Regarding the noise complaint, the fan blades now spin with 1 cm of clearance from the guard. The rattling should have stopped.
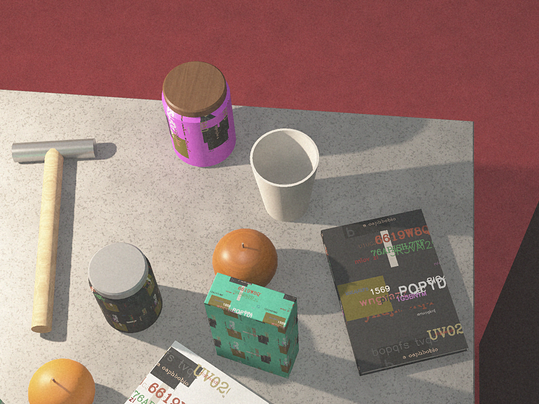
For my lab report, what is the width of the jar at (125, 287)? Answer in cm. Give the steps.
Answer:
Depth ≈ 110.8 cm
Edges: (97, 301), (153, 273)
Span in the image = √((153 - 97)² + (301 - 273)²) = 63 px
Focal length ≈ 940 px
Real span = depth × span in the image / focal length = 110.8 × 63 / 940 = 7.4 cm
